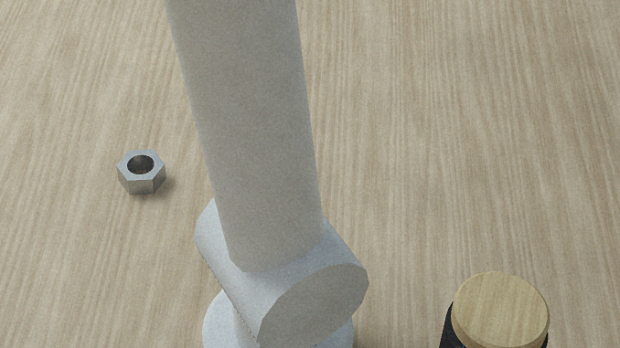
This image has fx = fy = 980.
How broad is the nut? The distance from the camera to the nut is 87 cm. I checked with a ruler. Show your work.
Depth = 87.0 cm (your figure)
Edges: (117, 173), (165, 171)
Apparent span = √((165 − 117)² + (173 − 171)²) = 48 px
Actual span = depth × apparent span ÷ focal length = 87.0 × 48 ÷ 980 = 4.3 cm
